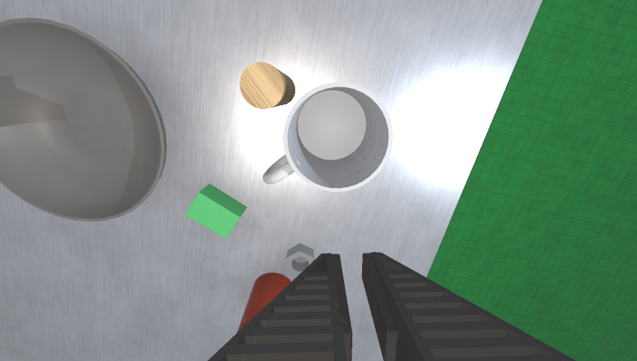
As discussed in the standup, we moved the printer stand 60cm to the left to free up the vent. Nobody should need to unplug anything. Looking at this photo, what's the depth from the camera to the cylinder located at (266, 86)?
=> I'd say 17.4cm.
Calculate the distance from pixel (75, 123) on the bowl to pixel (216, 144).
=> It comes to 14.5cm.
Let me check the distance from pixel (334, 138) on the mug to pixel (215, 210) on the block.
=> Looks like 14.7cm.
